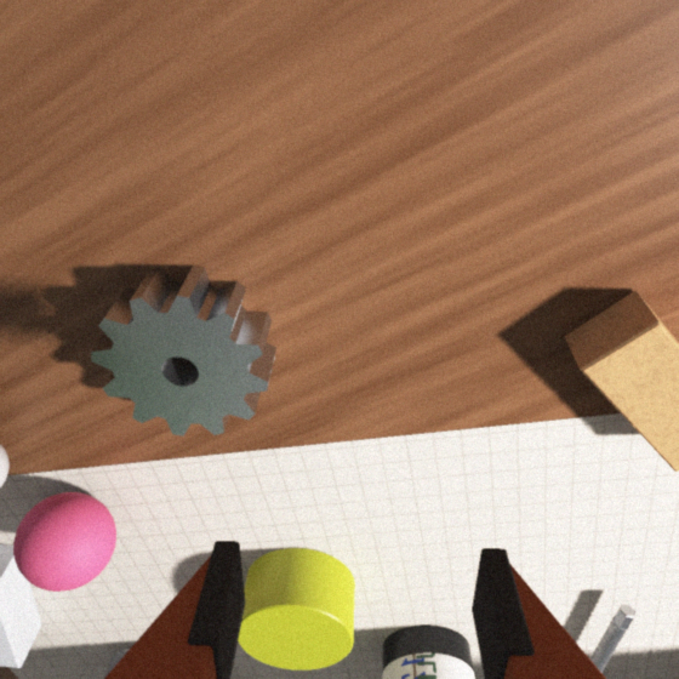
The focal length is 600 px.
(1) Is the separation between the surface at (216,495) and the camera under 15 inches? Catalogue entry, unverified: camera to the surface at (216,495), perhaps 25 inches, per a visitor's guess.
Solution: yes
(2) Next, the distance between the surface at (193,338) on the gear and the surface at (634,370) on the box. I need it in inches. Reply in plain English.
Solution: Roughly 6 inches.
